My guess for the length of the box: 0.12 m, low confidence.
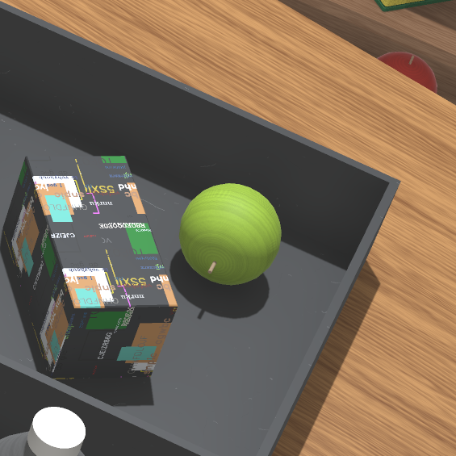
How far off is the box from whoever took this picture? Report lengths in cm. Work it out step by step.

Actual span: about 14.8 cm
Opposite edges: (56, 156), (124, 377)
Span in pixels = sqrt((124 - 56)^2 + (377 - 156)^2) = 231 px
Focal length: about 3140 px
Distance = focal length * actual span / span in pixels = 3140 * 14.8 / 231 = 201.2 cm
